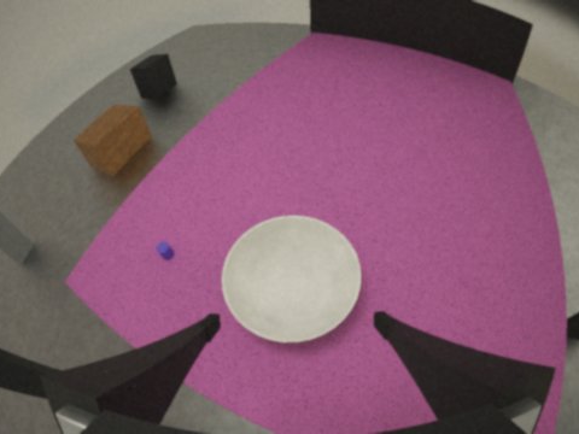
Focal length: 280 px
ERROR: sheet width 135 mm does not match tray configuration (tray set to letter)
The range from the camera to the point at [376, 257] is 410 mm.
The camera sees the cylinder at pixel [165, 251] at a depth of 414 mm.
